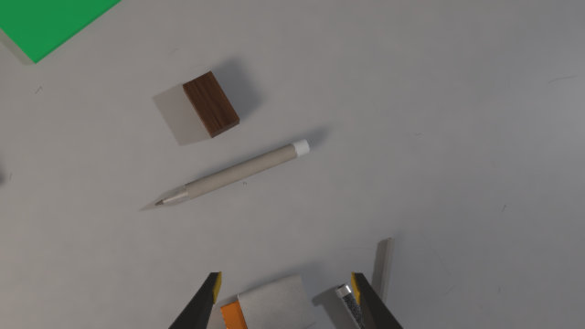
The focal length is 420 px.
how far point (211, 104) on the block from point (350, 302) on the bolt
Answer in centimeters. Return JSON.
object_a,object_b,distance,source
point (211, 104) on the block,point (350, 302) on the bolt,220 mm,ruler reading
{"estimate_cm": 22}
